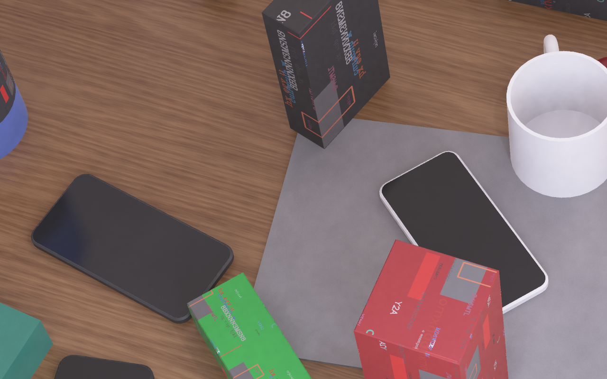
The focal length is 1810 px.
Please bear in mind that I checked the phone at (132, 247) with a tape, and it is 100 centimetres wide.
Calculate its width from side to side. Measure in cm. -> 100 centimetres can't be right. It looks like about 8 centimetres.
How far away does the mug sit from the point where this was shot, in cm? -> Around 148 centimetres.
